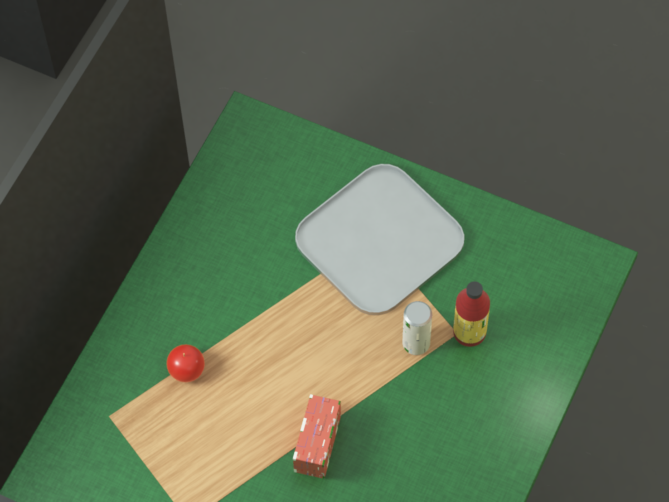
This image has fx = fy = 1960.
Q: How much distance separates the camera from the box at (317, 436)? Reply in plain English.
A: The camera depth at the box at (317, 436) is 3.61 meters.
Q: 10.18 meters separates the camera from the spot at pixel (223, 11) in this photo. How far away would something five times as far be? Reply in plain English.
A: That would be 50.9 meters.
